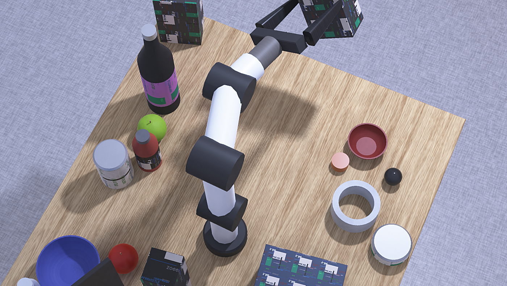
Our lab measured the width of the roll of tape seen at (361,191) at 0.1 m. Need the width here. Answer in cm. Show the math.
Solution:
True size ≈ 10.0 cm, as given
There's nothing to calculate: the width is 10.0 cm.
